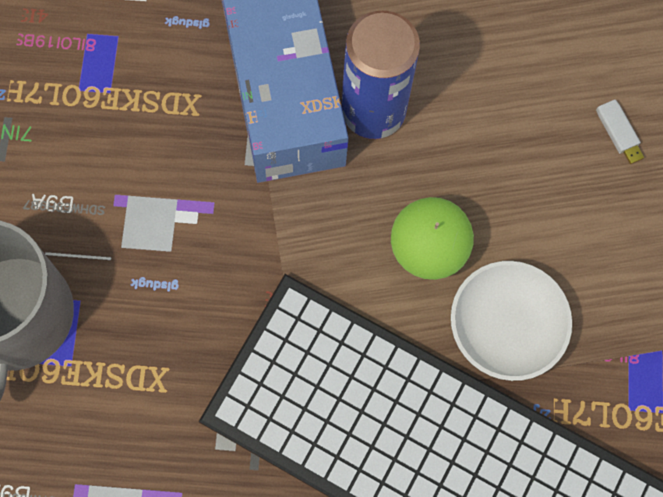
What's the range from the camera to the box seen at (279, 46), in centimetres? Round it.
94
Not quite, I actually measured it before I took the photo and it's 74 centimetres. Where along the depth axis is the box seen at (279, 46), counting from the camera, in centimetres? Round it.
74
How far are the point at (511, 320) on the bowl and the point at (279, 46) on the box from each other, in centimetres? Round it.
22
